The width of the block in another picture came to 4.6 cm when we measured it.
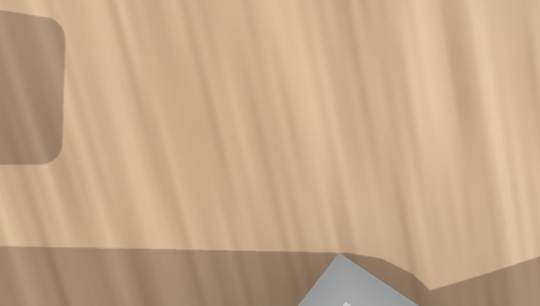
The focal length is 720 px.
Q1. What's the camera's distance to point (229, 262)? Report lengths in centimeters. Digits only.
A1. 15.9

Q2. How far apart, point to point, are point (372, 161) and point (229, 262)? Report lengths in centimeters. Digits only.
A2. 3.8

